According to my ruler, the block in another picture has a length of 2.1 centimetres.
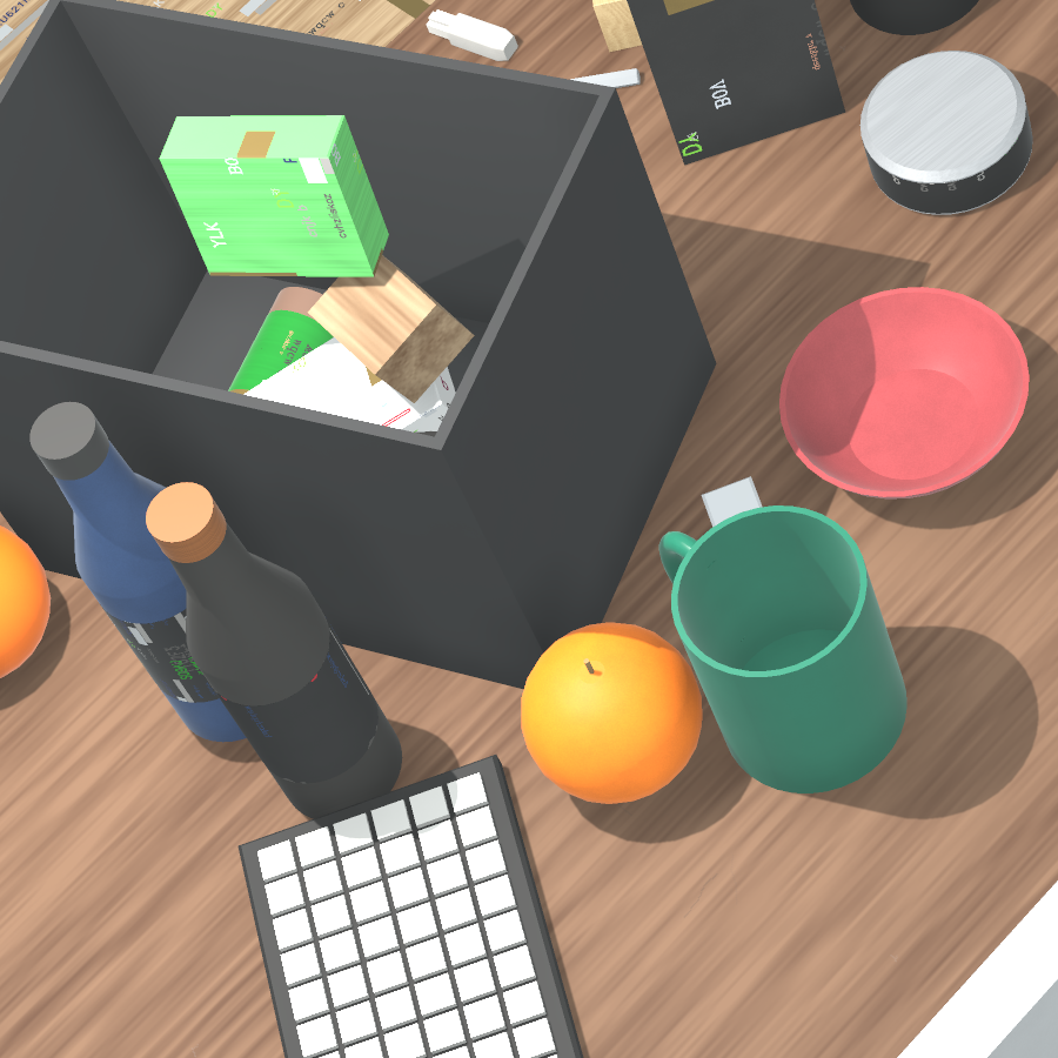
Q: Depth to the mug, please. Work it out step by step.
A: Physical span ≈ 13.8 cm
Endpoints: (742, 511), (834, 788)
Span in the image = sqrt((834 - 742)^2 + (788 - 511)^2) = 292 px
Focal length ≈ 3360 px
Distance from the camera = focal length * physical span / span in the image = 3360 * 13.8 / 292 = 158.8 cm
